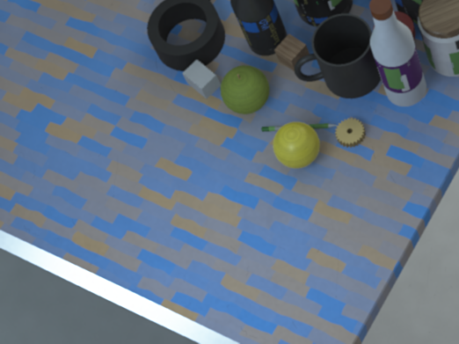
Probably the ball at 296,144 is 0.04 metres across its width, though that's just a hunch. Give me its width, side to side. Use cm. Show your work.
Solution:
Distance from the camera ≈ 251.0 cm
Endpoints: (280, 161), (313, 128)
Size in pixels = sqrt((313 - 280)^2 + (161 - 128)^2) = 47 px
Focal length ≈ 1760 px
True size = distance from the camera * size in pixels / focal length = 251.0 * 47 / 1760 = 6.7 cm
